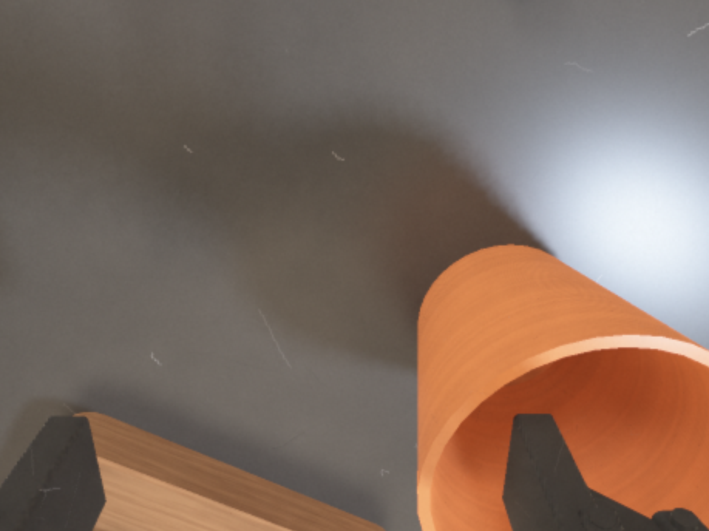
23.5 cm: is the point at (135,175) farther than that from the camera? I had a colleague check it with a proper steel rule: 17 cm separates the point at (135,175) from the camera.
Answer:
no
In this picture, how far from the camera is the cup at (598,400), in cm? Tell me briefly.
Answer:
18.2 cm.
